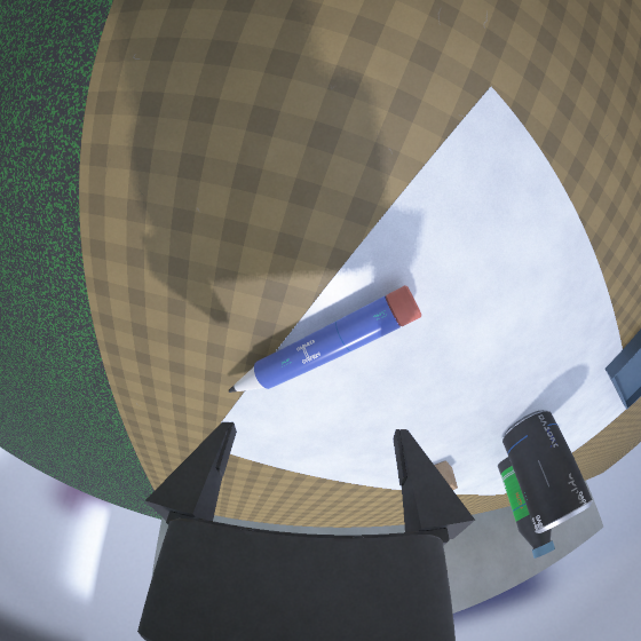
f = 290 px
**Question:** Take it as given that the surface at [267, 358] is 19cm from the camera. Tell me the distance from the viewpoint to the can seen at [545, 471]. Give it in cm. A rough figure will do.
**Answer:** 22cm

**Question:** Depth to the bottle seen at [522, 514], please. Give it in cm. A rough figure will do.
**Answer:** 29cm

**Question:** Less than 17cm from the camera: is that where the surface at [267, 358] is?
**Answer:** No

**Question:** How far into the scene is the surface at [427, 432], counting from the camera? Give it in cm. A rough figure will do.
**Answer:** 28cm

